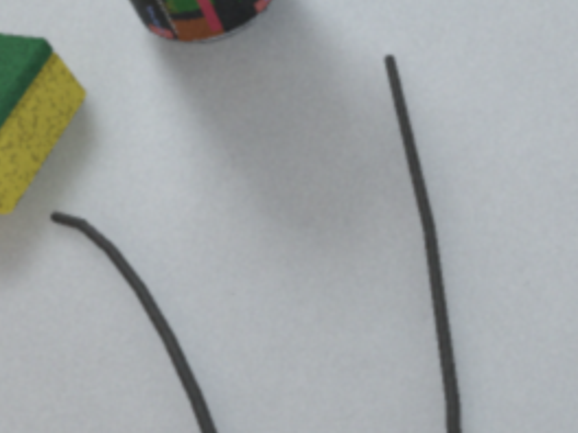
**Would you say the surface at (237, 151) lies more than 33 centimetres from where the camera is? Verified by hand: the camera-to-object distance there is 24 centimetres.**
No.

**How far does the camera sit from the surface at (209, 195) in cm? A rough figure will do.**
23 centimetres.

